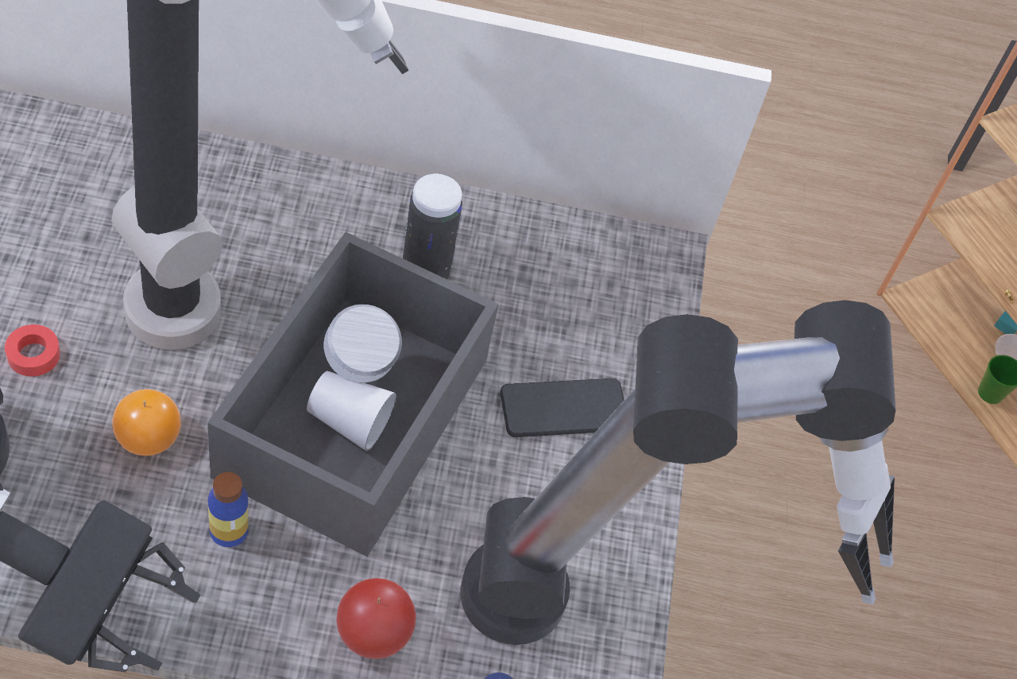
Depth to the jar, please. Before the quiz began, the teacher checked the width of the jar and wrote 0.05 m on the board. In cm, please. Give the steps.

Physical size = 5.0 cm (as stated)
Edge pixels: (408, 220), (458, 229)
Size in pixels = sqrt((458 - 408)^2 + (229 - 220)^2) = 51 px
Focal length ≈ 1550 px
Distance = focal length * physical size / size in pixels = 1550 * 5.0 / 51 = 152.0 cm
